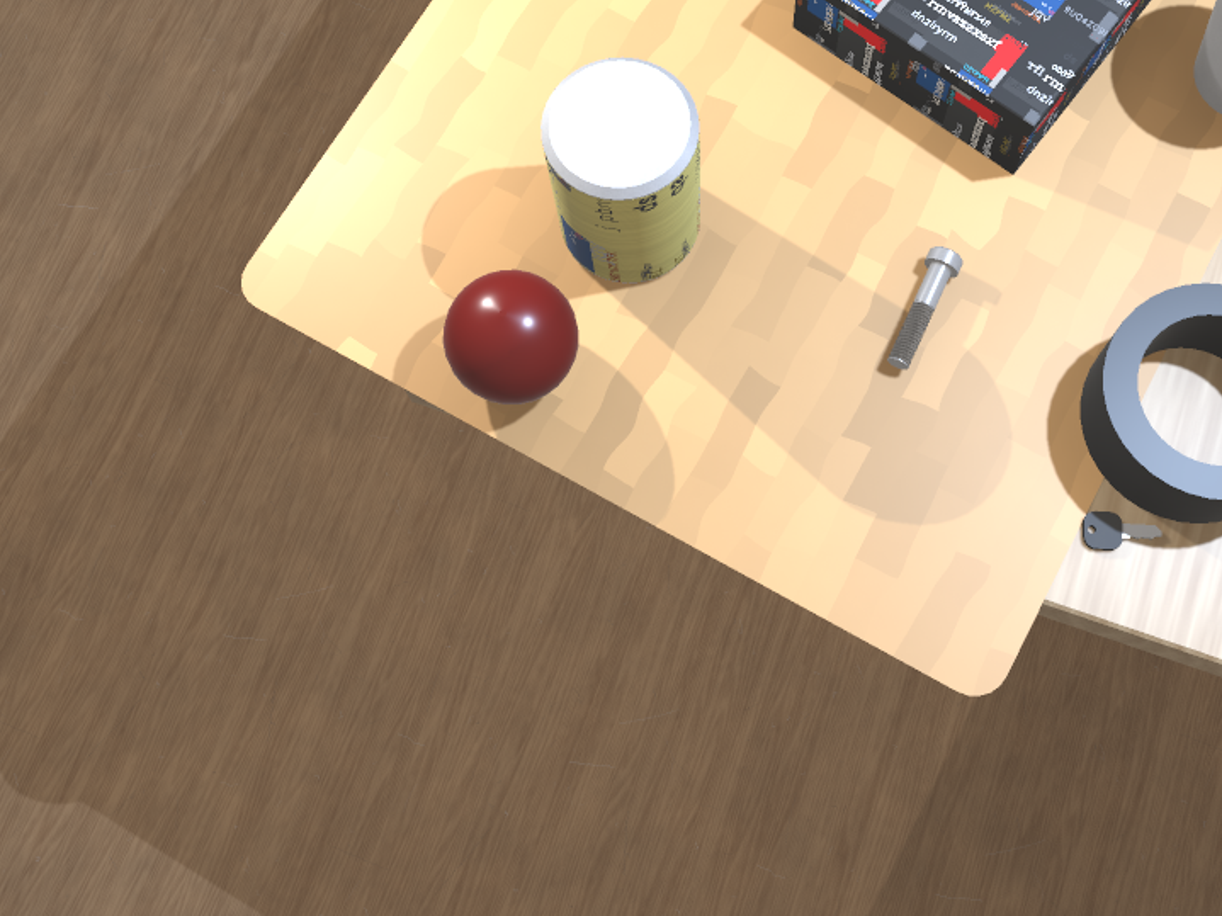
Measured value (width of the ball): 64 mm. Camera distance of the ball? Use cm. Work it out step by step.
Actual span ≈ 6.4 cm (given)
Opposite edges: (444, 337), (578, 337)
Apparent span = 578 - 444 = 134 px
Focal length ≈ 1550 px
Depth = focal length · actual span / apparent span = 1550 · 6.4 / 134 = 74.0 cm
